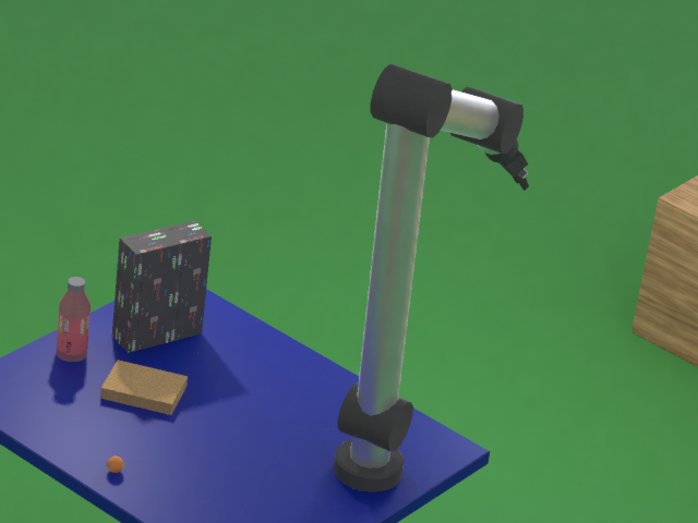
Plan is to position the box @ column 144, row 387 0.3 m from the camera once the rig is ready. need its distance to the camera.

4.65 m.

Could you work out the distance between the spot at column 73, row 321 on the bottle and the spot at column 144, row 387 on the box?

0.17 m.

